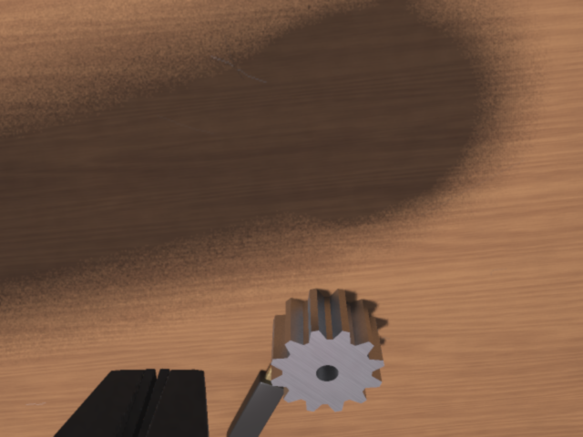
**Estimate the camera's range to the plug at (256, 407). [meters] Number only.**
0.232

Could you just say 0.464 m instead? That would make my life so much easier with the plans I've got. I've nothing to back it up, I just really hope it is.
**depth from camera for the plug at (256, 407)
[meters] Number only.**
0.232

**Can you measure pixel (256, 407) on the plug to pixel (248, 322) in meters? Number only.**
0.041

